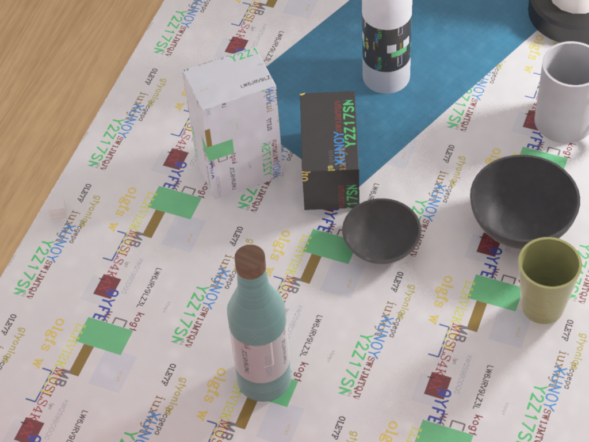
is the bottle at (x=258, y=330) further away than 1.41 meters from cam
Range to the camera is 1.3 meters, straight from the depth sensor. No.
